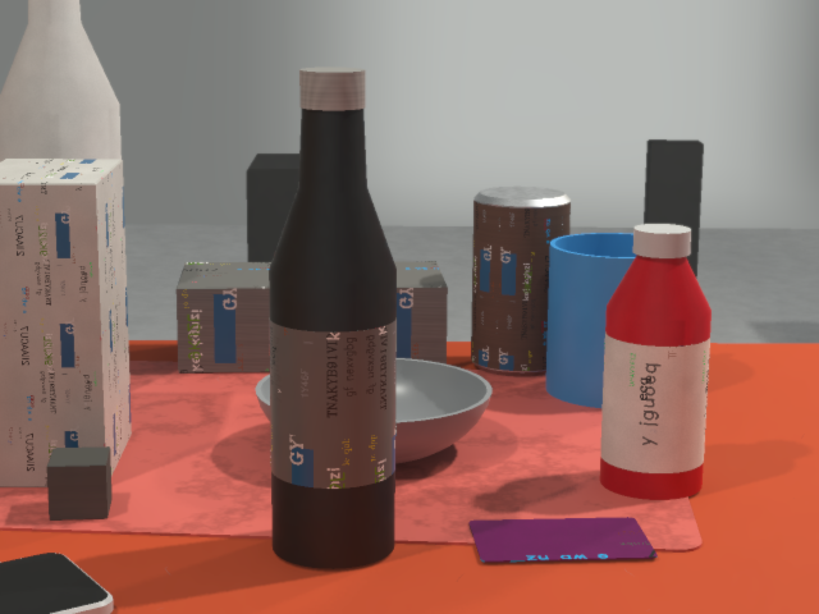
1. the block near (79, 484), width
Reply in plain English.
I'd say 3.1 cm.
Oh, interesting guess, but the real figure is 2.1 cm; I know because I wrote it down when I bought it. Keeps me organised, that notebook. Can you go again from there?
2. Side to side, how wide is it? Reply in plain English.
2.1 cm wide.
